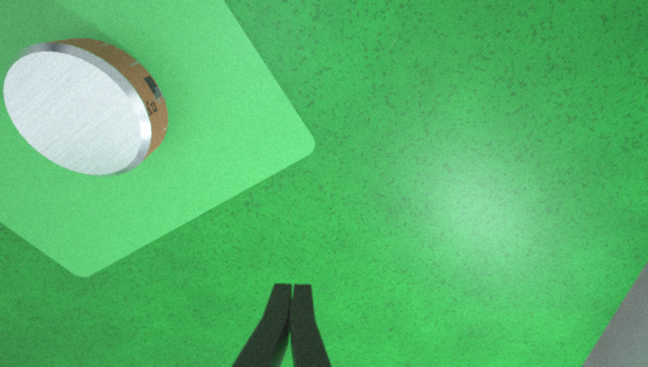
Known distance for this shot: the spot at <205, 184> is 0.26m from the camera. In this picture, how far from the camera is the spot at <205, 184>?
0.26m
